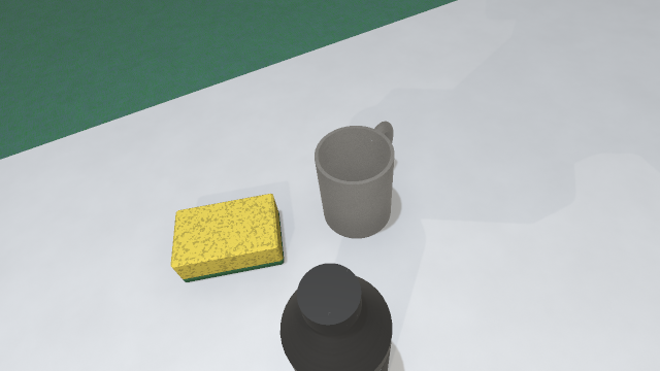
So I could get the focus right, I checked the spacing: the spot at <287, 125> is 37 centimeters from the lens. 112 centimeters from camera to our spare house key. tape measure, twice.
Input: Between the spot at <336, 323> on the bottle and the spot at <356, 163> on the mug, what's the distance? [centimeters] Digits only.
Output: 17.3
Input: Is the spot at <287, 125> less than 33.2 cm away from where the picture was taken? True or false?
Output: False
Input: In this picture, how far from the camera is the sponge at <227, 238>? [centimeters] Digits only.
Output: 26.6
